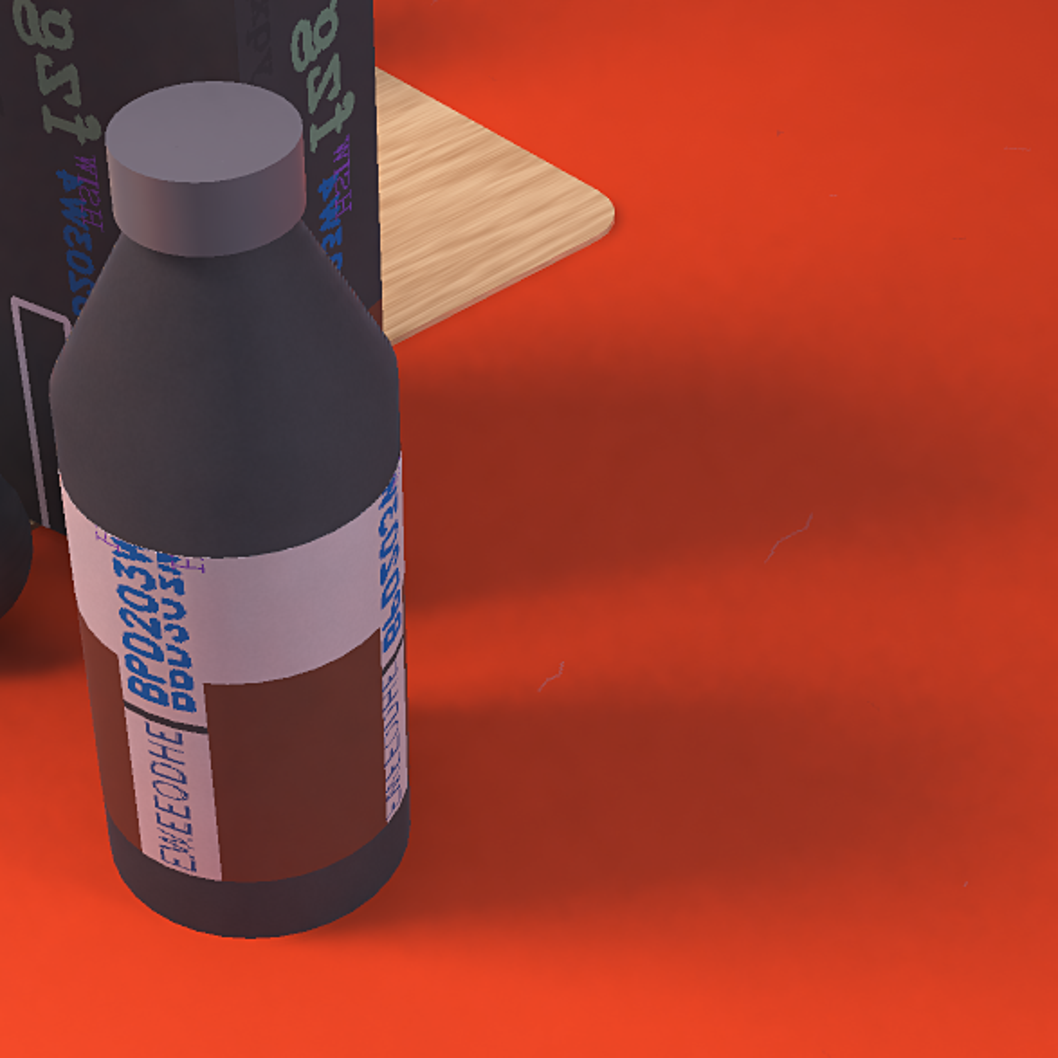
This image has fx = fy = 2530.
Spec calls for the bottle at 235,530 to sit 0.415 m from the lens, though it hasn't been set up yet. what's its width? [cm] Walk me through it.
Distance: about 41.6 cm
Edge pixels: (68, 531), (400, 488)
Size in pixels = sqrt((400 - 68)^2 + (531 - 488)^2) = 335 px
Real size = distance * size in pixels / focal length = 41.6 * 335 / 2530 = 5.5 cm
